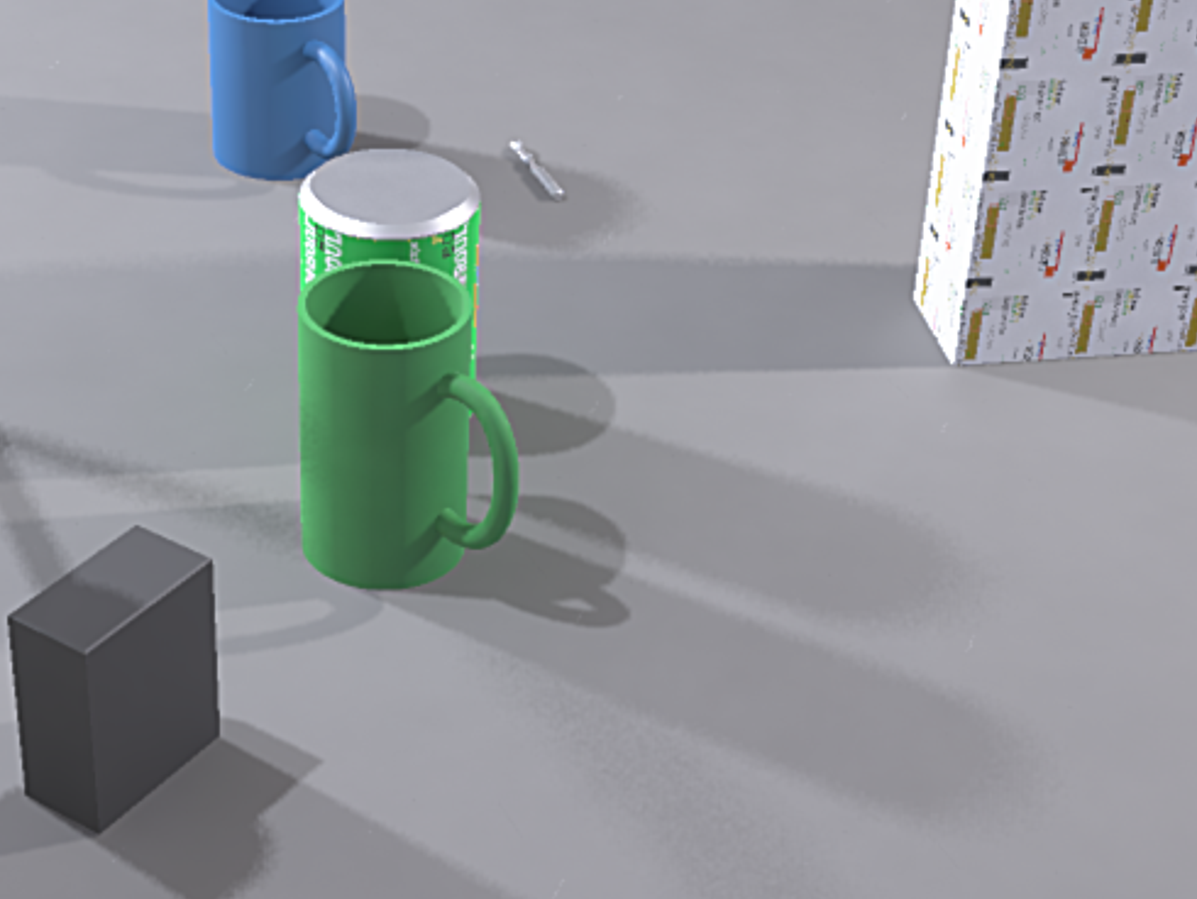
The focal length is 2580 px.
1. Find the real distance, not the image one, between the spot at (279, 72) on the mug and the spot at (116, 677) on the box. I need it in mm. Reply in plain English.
As the crow flies, the spot at (279, 72) on the mug to the spot at (116, 677) on the box is 472 mm.
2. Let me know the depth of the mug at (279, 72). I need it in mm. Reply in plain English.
The distance between the lens and the mug at (279, 72) is 1256 mm.
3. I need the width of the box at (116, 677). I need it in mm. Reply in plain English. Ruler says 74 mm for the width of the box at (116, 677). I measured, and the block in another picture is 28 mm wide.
Measured across, the box at (116, 677) comes to 74 mm.
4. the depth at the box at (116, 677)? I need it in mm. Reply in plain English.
Measured from the camera, the box at (116, 677) is 866 mm away.
